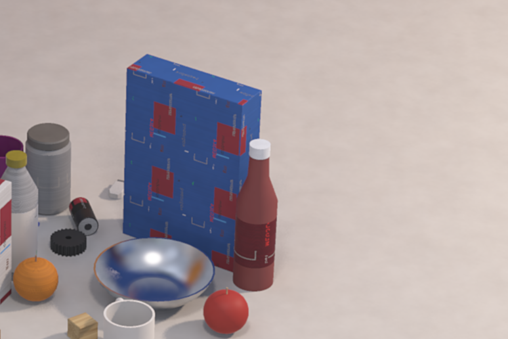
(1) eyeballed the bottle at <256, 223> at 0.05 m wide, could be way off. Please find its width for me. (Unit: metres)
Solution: Measured across, the bottle at <256, 223> comes to 0.06 m.
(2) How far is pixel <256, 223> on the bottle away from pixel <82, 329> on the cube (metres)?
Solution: The direct distance between pixel <256, 223> on the bottle and pixel <82, 329> on the cube works out to 0.3 m.
